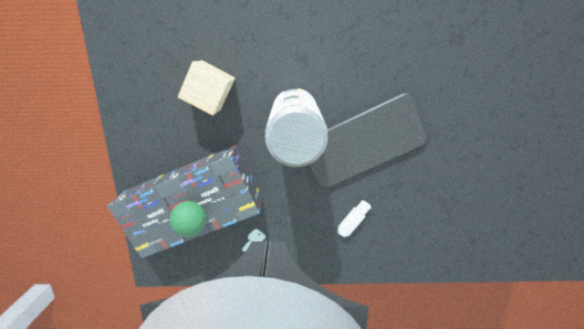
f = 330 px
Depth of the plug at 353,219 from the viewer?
0.437 meters
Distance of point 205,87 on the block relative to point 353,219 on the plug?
0.249 meters
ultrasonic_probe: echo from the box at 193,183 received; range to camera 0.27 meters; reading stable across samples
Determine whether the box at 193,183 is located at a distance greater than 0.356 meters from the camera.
no
